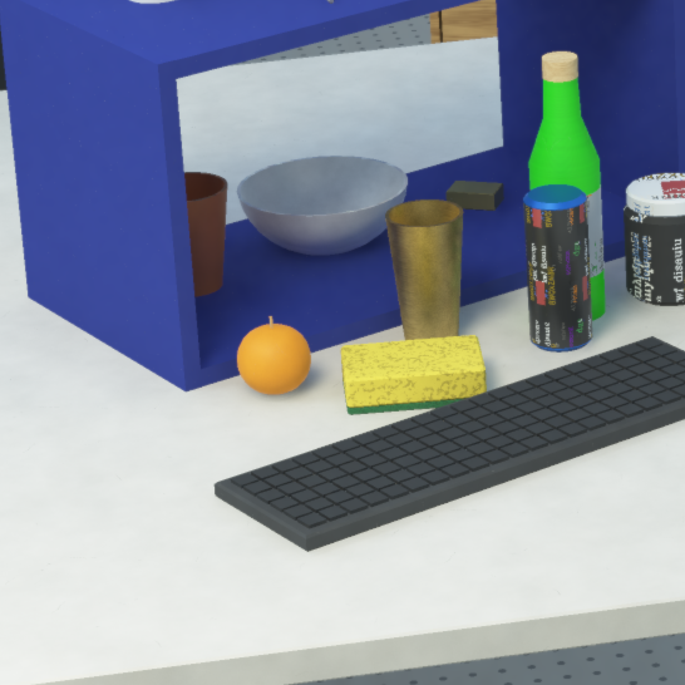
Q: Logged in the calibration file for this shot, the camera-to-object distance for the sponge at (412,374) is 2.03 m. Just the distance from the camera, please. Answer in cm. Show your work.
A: Depth ≈ 203.0 cm (your figure)
So the depth is 203.0 cm.
